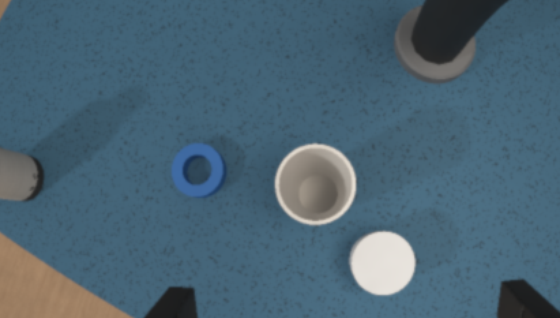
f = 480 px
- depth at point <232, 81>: 20.6 inches
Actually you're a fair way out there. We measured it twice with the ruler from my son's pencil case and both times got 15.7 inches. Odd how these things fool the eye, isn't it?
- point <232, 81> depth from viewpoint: 15.7 inches
